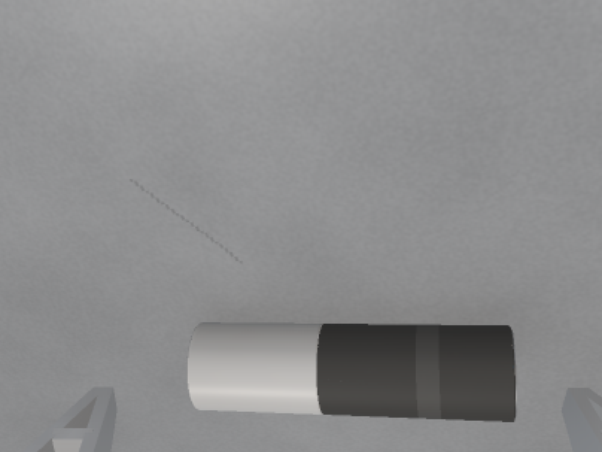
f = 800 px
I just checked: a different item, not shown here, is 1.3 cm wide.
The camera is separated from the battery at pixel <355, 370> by 12 cm.
